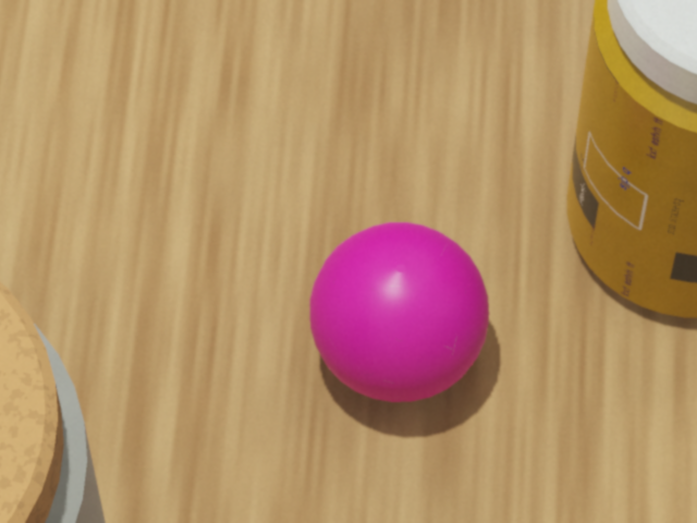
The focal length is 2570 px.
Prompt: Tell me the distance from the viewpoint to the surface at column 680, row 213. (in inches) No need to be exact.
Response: 23 inches.

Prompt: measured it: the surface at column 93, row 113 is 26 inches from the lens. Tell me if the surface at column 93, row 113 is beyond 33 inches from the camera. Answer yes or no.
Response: No.

